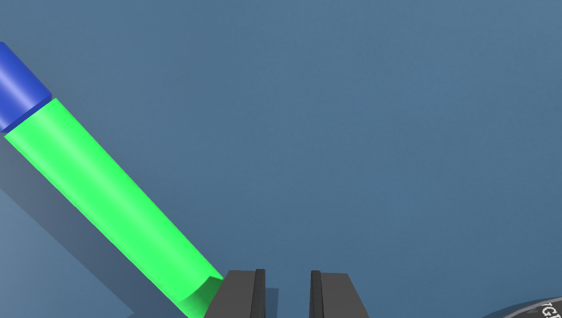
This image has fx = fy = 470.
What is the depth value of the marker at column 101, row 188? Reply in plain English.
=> The camera is 9.1 cm from the marker at column 101, row 188.
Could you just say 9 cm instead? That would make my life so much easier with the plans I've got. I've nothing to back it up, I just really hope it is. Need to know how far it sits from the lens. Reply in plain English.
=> Looks like 9.1 cm.
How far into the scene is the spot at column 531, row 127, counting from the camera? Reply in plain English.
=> Roughly 9.6 cm.
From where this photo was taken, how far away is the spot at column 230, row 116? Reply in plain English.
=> I'd estimate 9.6 cm.
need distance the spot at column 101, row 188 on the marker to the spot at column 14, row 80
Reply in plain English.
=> That's roughly 2.5 cm.
